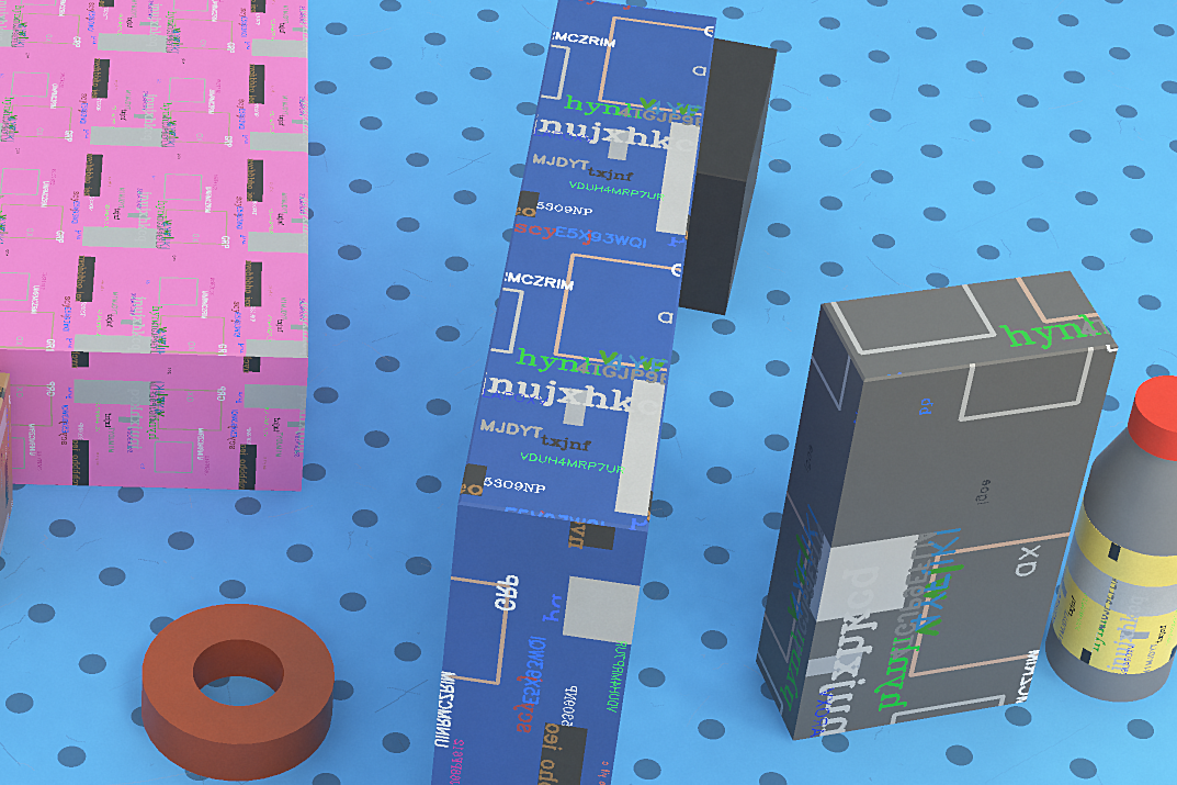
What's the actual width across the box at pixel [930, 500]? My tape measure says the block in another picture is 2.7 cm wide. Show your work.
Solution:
Depth ≈ 116.3 cm
Edge pixels: (788, 479), (1070, 531)
Size in pixels = √((1070 − 788)² + (531 − 479)²) = 287 px
Focal length ≈ 3360 px
Real size = depth × size in pixels / focal length = 116.3 × 287 / 3360 = 9.9 cm
